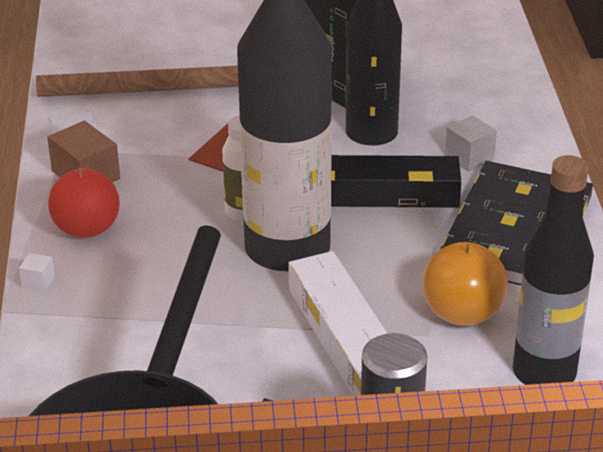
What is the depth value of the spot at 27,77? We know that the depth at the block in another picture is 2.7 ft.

10.4 ft

